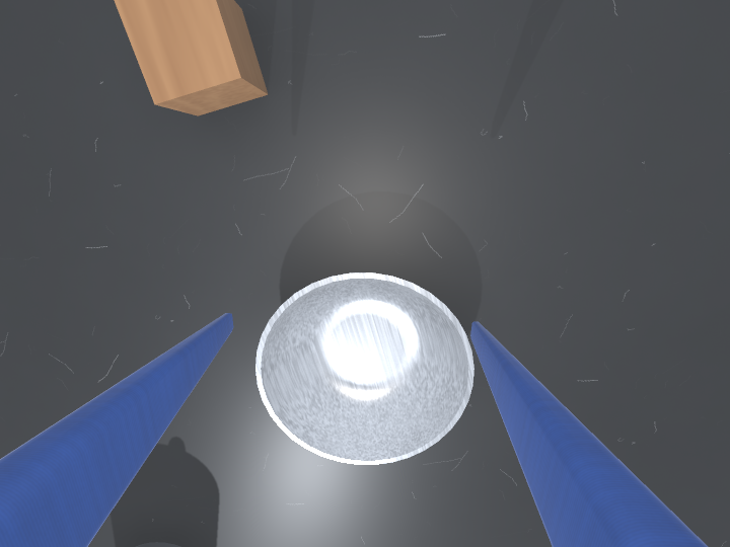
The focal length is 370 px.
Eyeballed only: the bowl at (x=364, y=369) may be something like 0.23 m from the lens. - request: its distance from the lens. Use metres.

0.238 m

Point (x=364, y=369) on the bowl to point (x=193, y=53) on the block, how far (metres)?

0.19 m

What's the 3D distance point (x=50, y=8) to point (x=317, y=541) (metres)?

0.38 m

